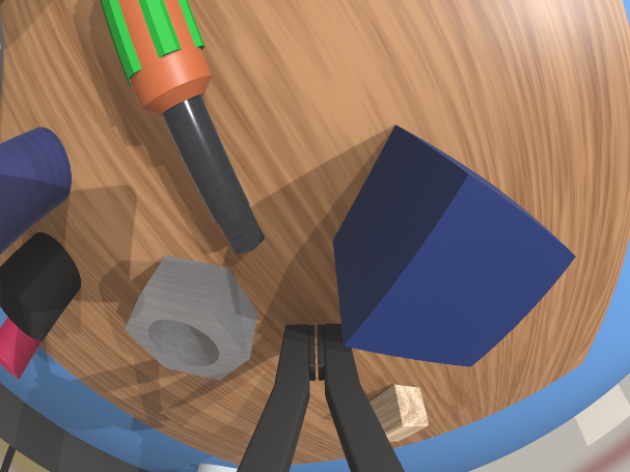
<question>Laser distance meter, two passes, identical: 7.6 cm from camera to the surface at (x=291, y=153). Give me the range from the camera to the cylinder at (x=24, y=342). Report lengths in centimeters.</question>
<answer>10.8 cm</answer>
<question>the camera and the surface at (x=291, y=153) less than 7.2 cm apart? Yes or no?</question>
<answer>No</answer>
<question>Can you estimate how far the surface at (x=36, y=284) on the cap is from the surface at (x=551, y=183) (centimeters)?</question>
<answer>20.8 cm</answer>
